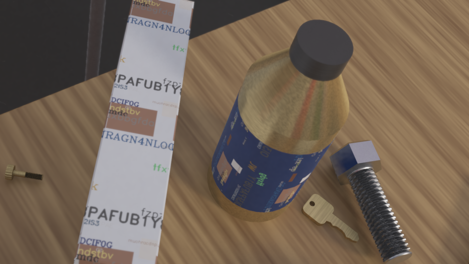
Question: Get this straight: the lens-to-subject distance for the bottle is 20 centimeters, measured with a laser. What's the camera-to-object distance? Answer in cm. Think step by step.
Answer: Distance from the camera: about 20.0 cm (from the question)
There's nothing to calculate: the depth is 20.0 cm.
